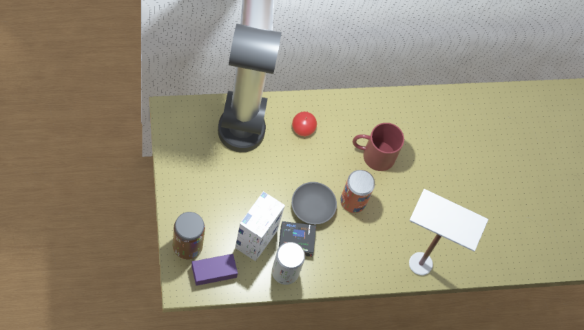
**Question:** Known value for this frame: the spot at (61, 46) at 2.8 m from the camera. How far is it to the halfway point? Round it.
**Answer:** Going by the figure you gave, it's 1.4 m.

